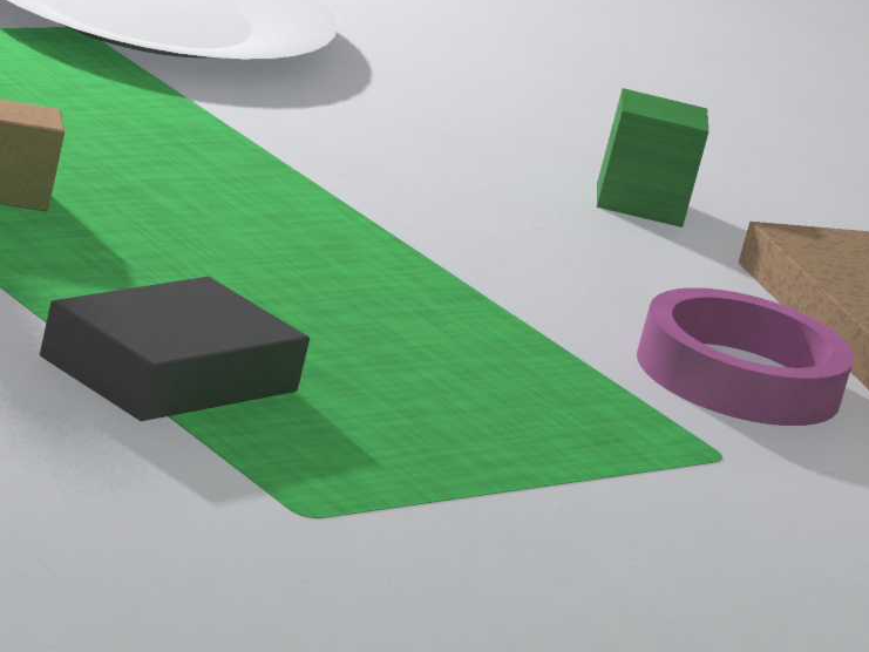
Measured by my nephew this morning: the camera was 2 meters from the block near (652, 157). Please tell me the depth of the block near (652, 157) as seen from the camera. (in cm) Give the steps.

Distance ≈ 200.0 cm (given)
There's nothing to calculate: the depth is 200.0 cm.
